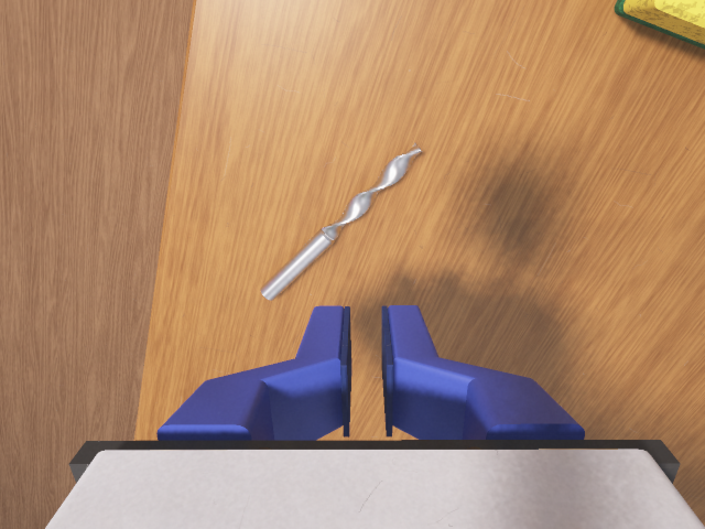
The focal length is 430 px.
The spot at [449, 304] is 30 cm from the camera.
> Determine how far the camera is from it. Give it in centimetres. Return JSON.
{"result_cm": 30}
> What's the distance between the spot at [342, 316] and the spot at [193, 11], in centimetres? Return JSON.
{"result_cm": 19}
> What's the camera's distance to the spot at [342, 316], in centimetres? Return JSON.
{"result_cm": 14}
